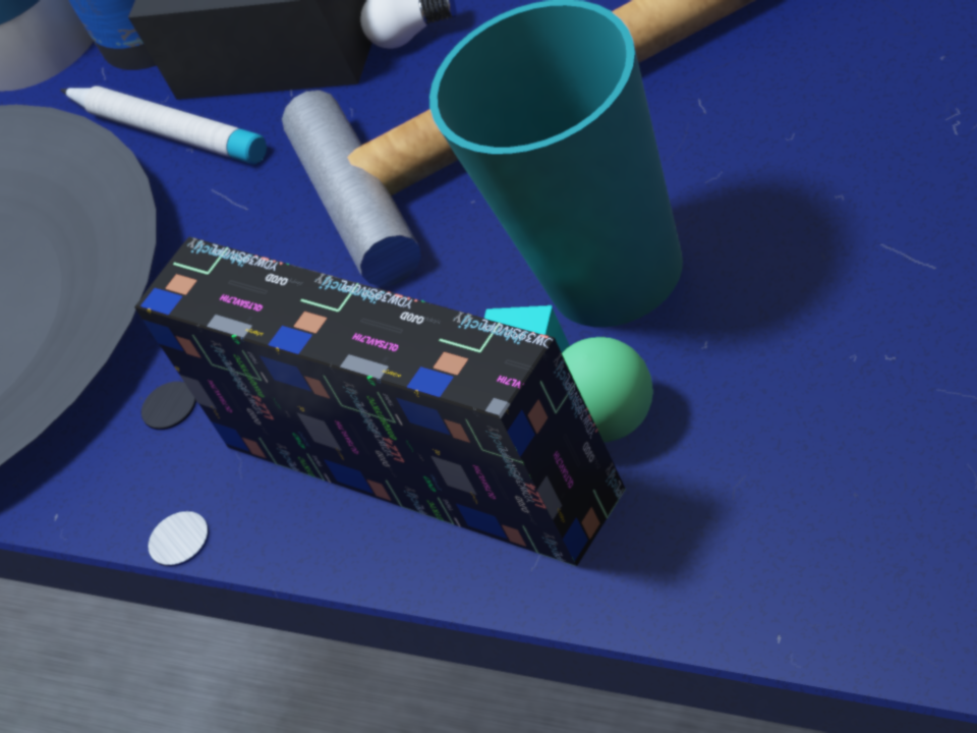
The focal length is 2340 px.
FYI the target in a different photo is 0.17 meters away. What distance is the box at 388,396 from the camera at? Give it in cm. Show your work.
Physical size ≈ 19.2 cm
Endpoints: (136, 305), (616, 469)
Apparent size = √((616 − 136)² + (469 − 305)²) = 507 px
Depth = focal length × physical size / apparent size = 2340 × 19.2 / 507 = 88.6 cm
